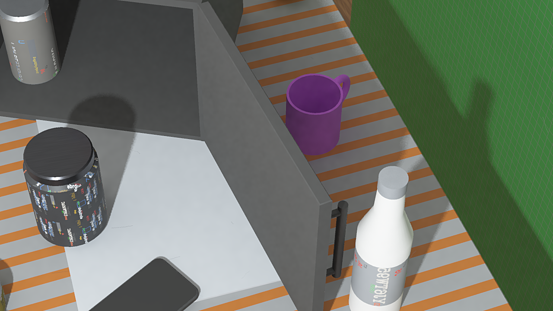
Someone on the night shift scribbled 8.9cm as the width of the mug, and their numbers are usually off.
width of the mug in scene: 6.9cm
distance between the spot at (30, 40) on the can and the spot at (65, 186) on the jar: 27.1cm
